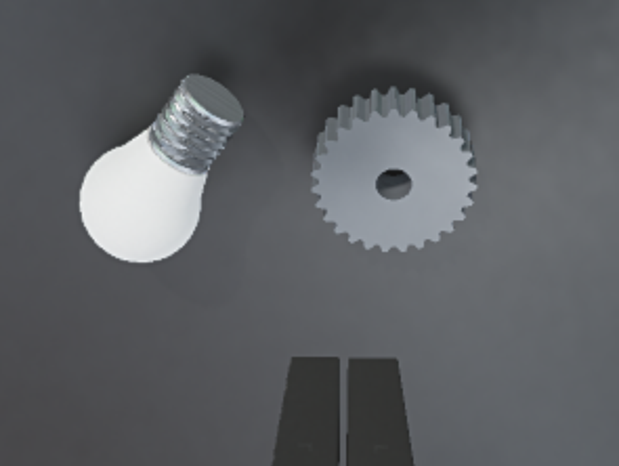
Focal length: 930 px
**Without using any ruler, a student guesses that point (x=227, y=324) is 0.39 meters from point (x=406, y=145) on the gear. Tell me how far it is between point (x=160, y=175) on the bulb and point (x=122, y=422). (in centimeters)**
8 centimetres

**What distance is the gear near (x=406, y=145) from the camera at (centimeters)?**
15.7 centimetres

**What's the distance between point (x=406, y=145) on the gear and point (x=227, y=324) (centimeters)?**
5.9 centimetres

